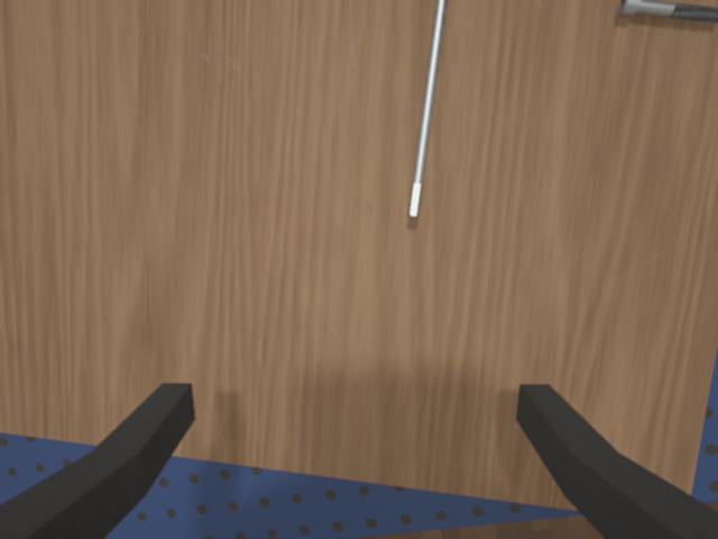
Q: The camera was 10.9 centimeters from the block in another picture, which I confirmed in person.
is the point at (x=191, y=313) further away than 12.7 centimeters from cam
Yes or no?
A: Yes
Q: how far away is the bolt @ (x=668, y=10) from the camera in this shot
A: 11.9 centimeters
